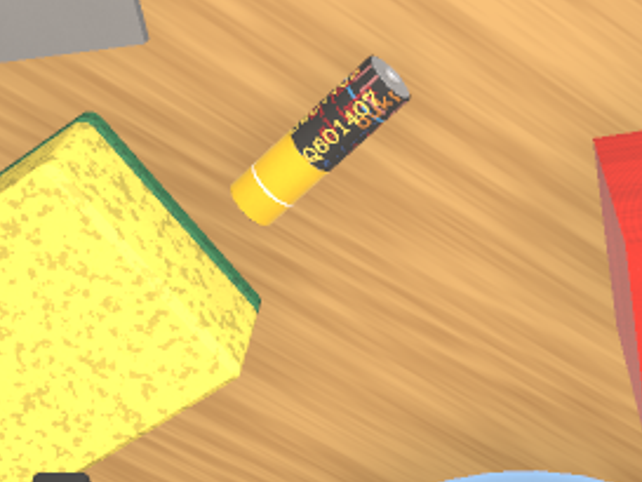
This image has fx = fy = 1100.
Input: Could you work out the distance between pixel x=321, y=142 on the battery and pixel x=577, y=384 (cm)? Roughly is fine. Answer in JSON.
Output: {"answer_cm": 11}
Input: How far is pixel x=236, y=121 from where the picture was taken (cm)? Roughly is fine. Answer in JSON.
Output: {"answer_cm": 28}
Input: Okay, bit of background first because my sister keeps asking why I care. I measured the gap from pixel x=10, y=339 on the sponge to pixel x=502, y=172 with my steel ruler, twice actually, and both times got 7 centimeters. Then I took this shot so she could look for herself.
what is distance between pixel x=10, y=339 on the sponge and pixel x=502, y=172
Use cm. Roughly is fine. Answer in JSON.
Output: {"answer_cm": 7}
